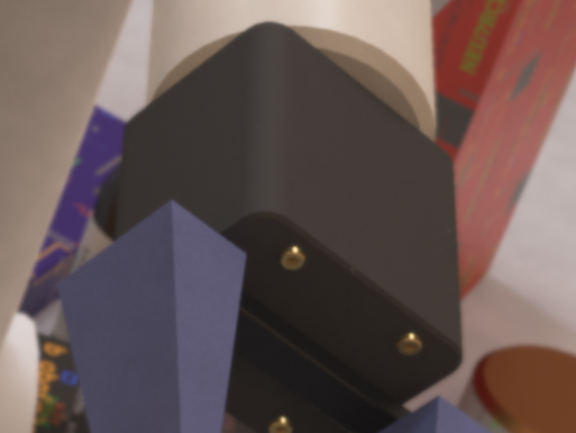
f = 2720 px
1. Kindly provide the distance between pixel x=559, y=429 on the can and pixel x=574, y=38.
0.184m
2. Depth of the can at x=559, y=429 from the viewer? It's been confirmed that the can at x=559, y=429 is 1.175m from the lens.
1.175m
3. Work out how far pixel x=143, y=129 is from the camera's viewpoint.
0.583m
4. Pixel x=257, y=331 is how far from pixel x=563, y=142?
0.962m
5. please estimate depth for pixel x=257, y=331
0.544m
